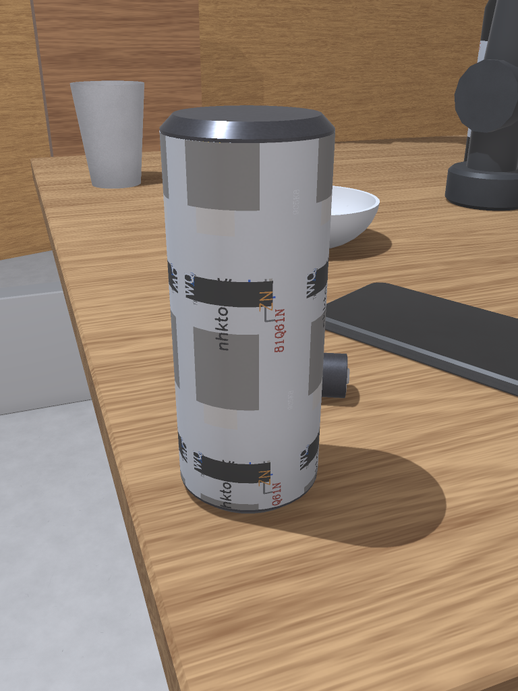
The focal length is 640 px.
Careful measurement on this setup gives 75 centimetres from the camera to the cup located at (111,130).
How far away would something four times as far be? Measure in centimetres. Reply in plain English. That comes to 300 centimetres.
